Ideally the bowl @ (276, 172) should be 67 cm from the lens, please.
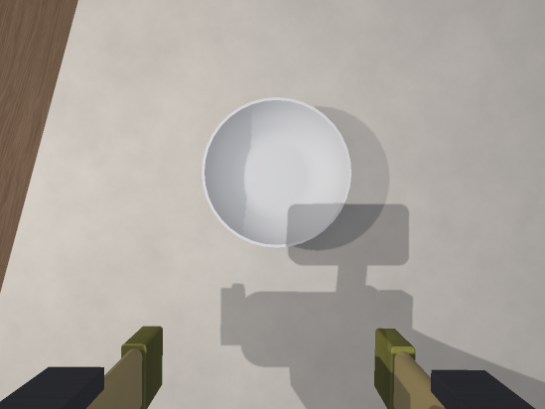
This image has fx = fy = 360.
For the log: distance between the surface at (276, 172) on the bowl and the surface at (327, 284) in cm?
14.8 cm

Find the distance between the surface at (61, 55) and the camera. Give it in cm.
113.5 cm

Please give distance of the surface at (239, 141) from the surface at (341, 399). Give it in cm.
33.6 cm

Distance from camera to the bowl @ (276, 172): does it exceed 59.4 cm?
No

